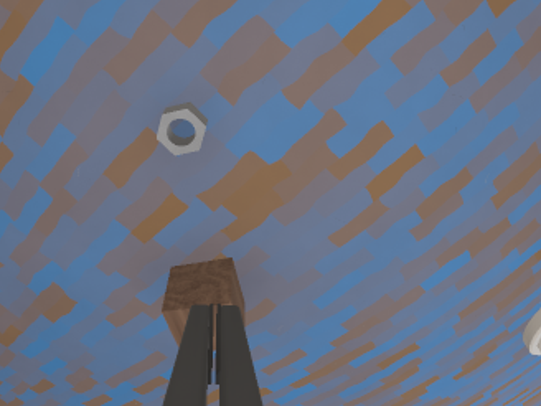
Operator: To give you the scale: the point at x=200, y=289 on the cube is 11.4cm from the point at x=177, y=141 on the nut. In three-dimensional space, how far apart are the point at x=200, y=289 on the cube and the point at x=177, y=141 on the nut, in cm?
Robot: 11.4cm
